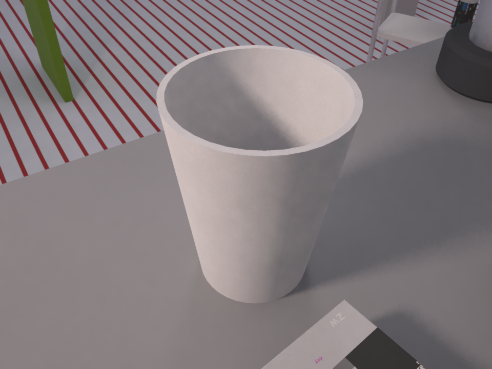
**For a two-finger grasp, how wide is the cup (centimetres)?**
7.1 cm

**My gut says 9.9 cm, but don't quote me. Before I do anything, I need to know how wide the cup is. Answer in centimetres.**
7.1 cm

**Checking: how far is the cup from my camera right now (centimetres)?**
17.3 cm

